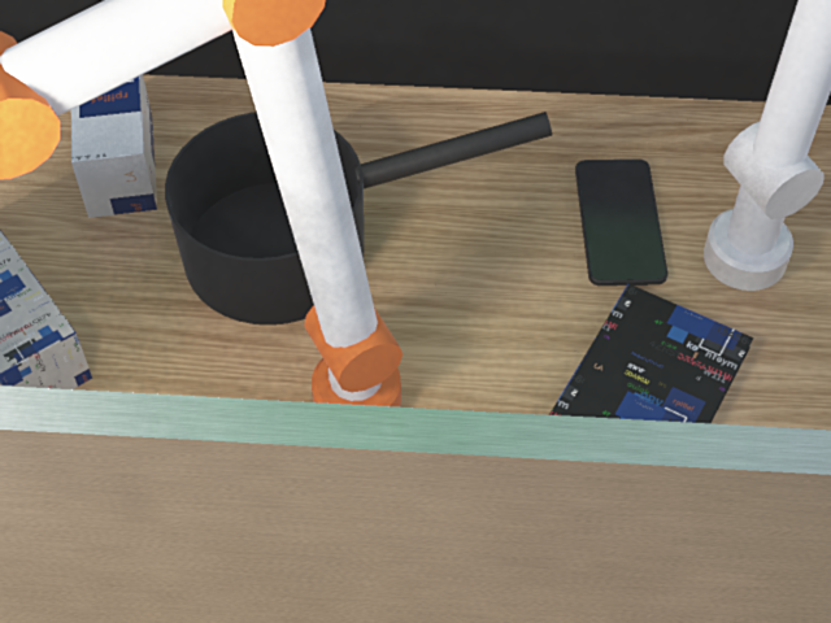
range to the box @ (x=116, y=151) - 1194 mm.
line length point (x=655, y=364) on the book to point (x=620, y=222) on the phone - 161 mm.
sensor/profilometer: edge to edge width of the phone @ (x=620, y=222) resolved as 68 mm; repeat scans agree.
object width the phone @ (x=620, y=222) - 68 mm.
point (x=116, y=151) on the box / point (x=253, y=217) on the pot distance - 132 mm.
